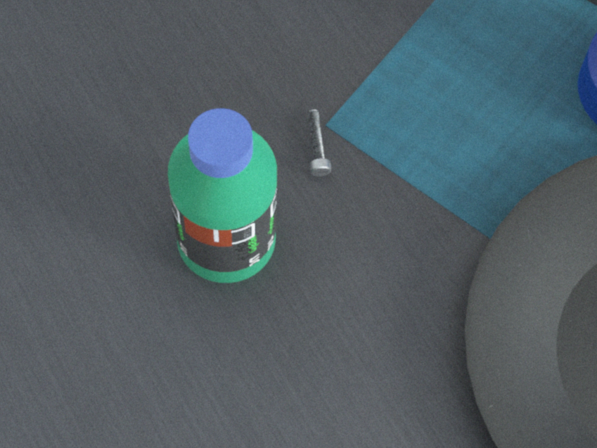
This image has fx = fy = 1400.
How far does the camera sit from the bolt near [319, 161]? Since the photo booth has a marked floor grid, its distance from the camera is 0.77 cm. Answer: That 0.77 cm doesn't fit this picture. I'd estimate 76.1 cm.
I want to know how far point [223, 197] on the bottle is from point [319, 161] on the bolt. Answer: 11.1 cm
